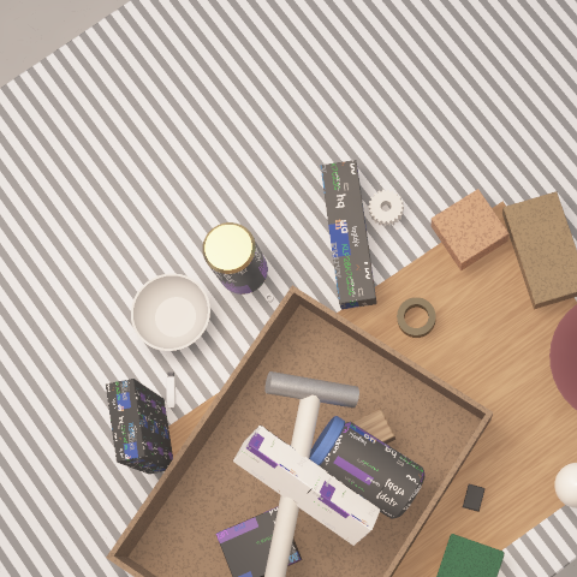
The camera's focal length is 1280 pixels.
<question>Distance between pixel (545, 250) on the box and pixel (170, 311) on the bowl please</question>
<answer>Measured point to point, pixel (545, 250) on the box and pixel (170, 311) on the bowl are 0.5 metres apart.</answer>
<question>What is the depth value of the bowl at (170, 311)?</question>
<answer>In camera coordinates, the bowl at (170, 311) has a depth of 1.68 metres.</answer>
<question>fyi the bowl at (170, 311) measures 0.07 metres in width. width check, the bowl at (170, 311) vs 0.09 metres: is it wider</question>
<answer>No</answer>
